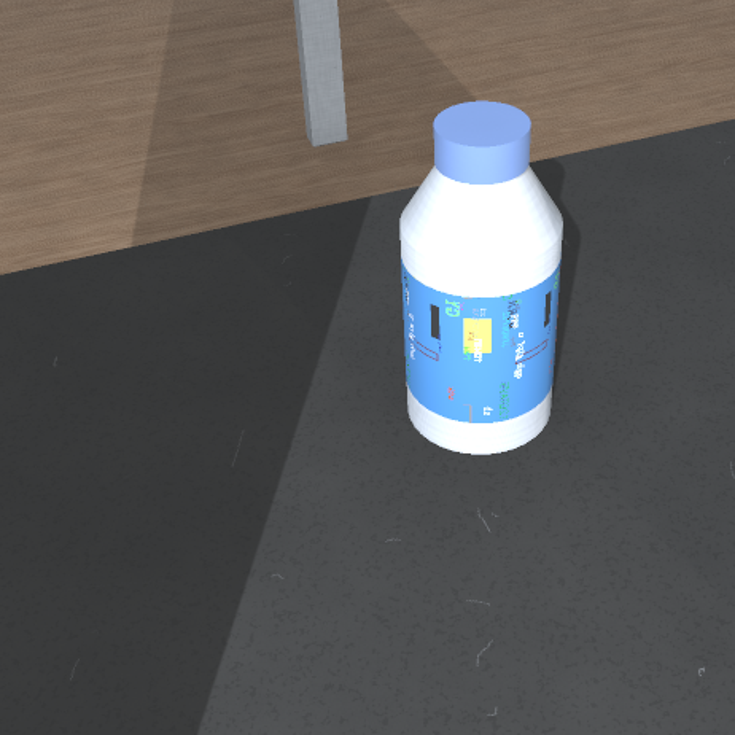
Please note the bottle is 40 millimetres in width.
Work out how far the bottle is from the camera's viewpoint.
274 millimetres from the camera.
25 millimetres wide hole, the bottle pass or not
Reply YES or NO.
NO
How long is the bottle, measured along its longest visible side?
96 millimetres.
